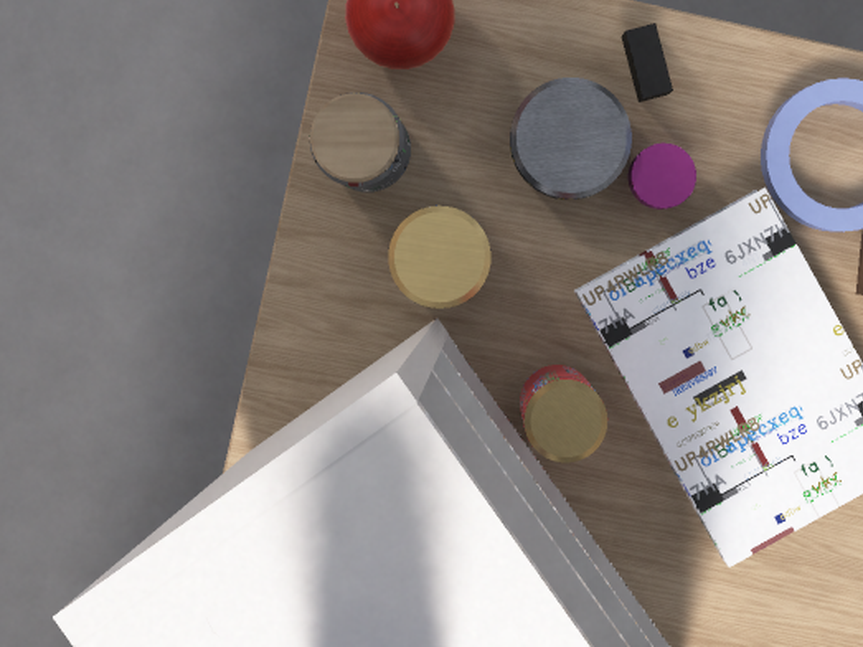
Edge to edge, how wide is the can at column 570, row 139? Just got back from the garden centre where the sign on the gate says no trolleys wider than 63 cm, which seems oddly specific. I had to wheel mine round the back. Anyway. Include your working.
Distance from the camera ≈ 107.1 cm
Edge pixels: (510, 138), (631, 138)
Size in pixels = 631 - 510 = 121 px
Focal length ≈ 1540 px
Physical size = distance from the camera × size in pixels / focal length = 107.1 × 121 / 1540 = 8.4 cm
